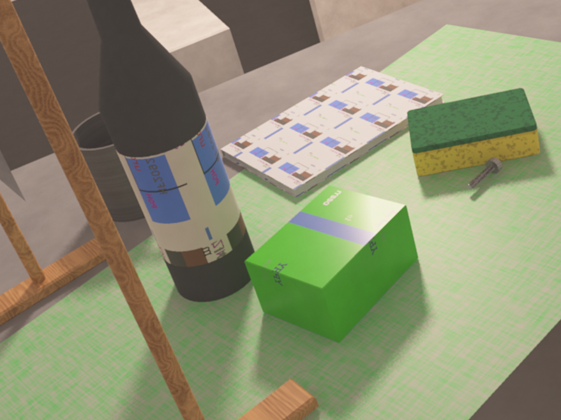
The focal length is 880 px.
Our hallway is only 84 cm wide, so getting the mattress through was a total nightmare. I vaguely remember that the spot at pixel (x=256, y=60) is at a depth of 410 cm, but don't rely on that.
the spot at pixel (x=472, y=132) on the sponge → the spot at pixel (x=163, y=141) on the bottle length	30 cm
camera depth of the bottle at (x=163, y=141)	66 cm
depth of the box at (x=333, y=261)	66 cm
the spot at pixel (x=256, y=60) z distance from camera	342 cm
